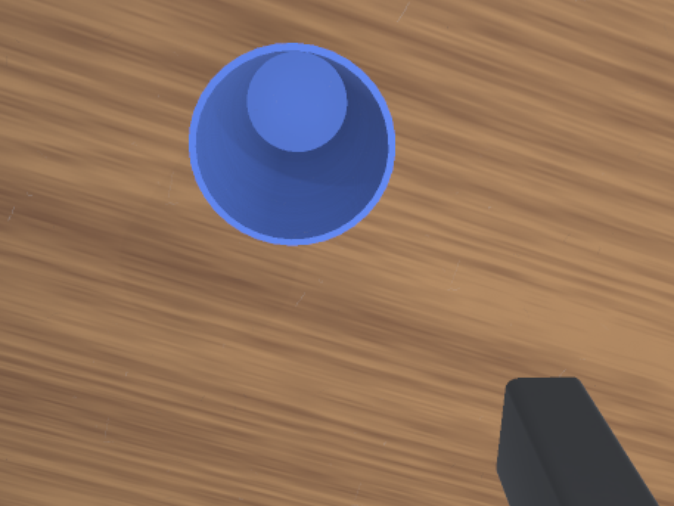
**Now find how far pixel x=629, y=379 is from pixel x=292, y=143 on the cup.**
It comes to 10.6 inches.

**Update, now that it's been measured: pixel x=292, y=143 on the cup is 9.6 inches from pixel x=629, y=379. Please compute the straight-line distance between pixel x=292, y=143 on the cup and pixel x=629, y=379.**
Straight line: 9.6 inches.

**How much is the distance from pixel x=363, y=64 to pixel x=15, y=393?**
It comes to 10.9 inches.

